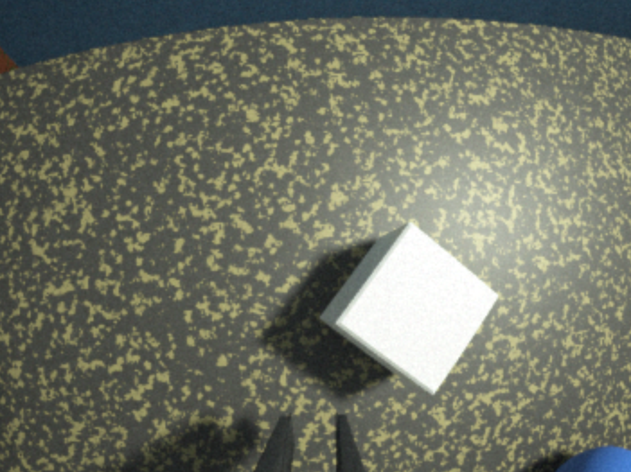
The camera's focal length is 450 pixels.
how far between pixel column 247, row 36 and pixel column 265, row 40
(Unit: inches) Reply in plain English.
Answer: Around 0.4 inches, point to point.
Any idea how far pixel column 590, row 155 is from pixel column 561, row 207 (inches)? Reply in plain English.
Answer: Roughly 1.7 inches.
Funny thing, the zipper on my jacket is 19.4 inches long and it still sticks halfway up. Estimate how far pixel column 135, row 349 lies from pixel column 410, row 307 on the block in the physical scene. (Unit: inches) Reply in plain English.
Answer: I get 4.8 inches.
